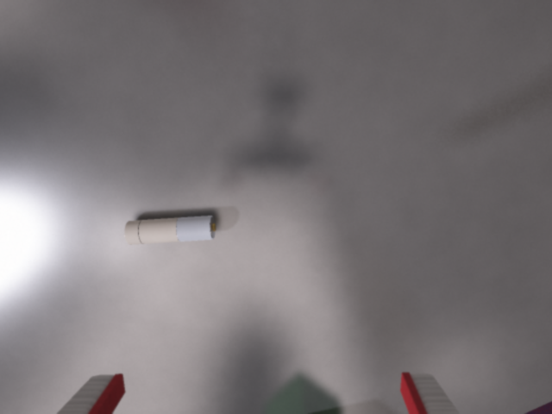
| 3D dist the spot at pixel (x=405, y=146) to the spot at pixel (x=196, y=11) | 5.4 in |
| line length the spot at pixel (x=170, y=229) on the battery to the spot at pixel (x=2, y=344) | 5.9 in |
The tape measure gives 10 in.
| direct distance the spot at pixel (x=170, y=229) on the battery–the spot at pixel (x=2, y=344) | 10 in |
